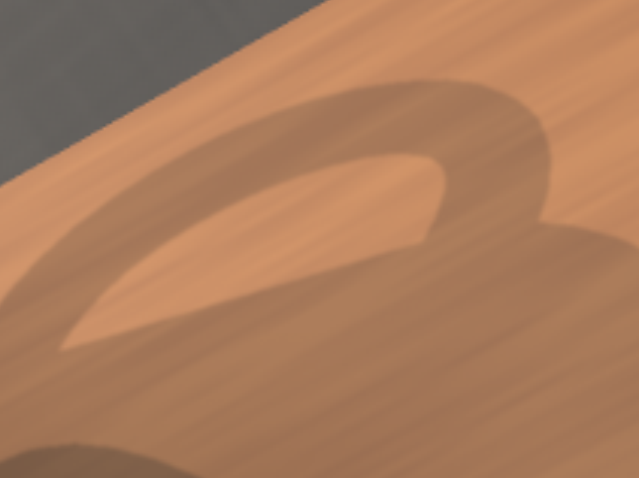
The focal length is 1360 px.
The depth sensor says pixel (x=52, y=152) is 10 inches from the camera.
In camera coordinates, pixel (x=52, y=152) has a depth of 10 inches.
